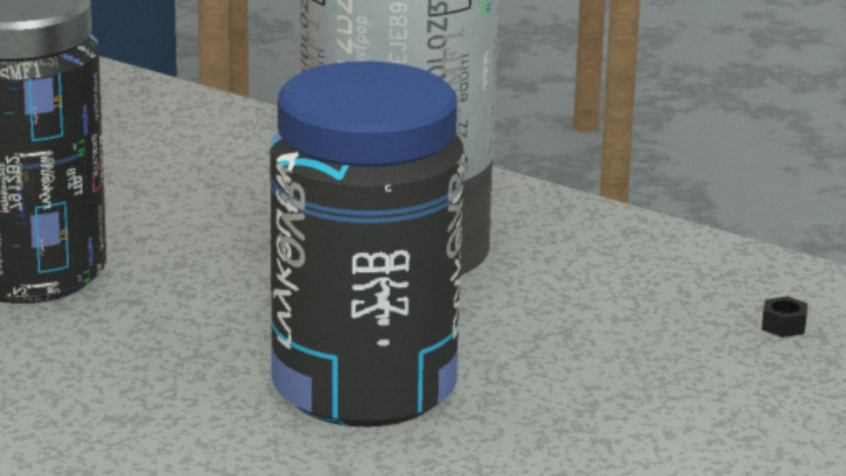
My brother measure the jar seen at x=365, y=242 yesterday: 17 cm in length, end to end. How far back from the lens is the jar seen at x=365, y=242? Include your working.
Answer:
Real size = 17.0 cm (your figure)
Edge pixels: (366, 62), (366, 426)
Size in the image = 426 − 62 = 364 px
Focal length ≈ 2830 px
Distance from the camera = focal length × real size / size in the image = 2830 × 17.0 / 364 = 132.2 cm
